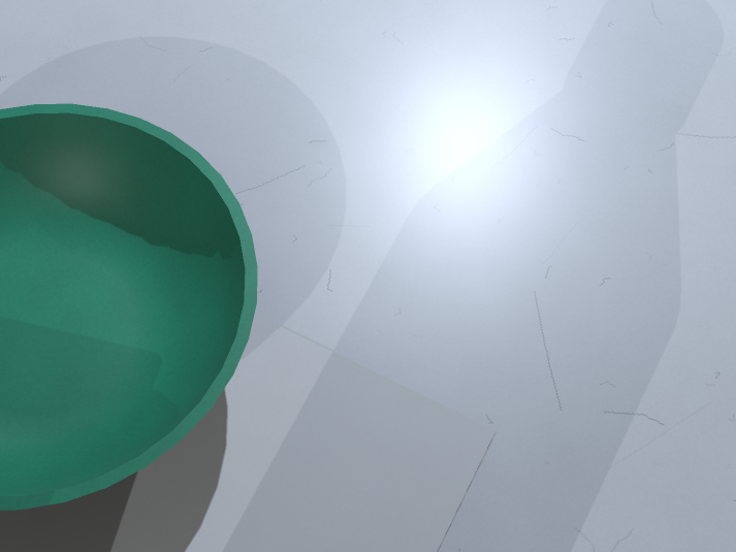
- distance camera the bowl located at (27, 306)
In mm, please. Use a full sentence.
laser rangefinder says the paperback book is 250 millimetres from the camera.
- Measured from the camera, the bowl located at (27, 306) is 306 millimetres away.
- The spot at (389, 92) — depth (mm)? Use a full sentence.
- In camera coordinates, the spot at (389, 92) has a depth of 348 millimetres.
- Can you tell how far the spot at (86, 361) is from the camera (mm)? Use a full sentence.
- The camera sees the spot at (86, 361) at a depth of 300 millimetres.
